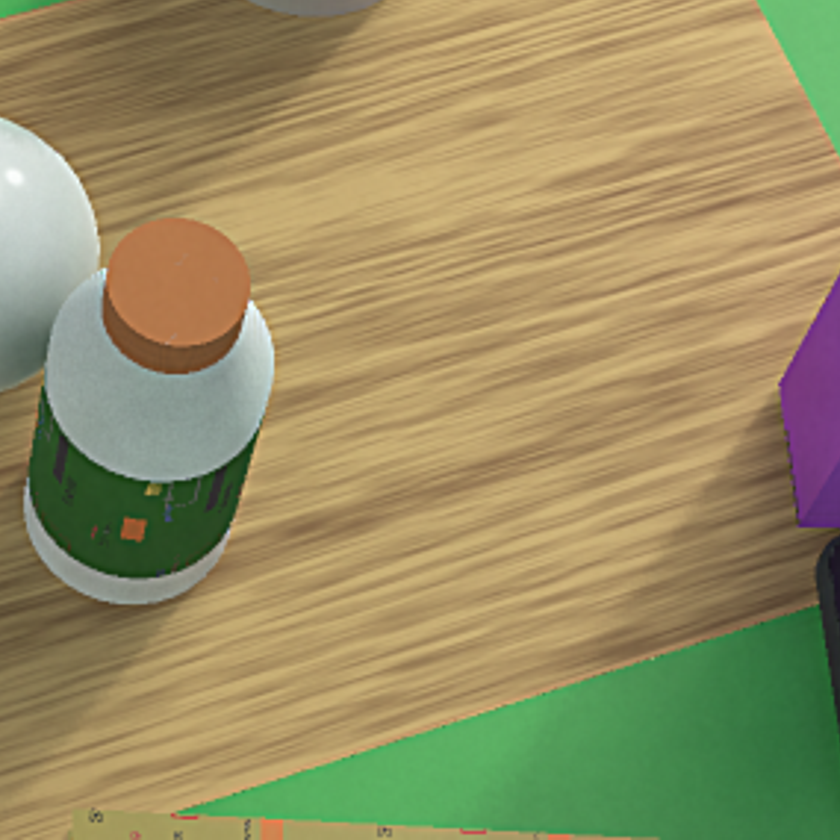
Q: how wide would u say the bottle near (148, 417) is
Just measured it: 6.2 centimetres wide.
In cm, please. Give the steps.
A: Physical span = 6.2 cm (your figure)
Answer: 6.2 cm
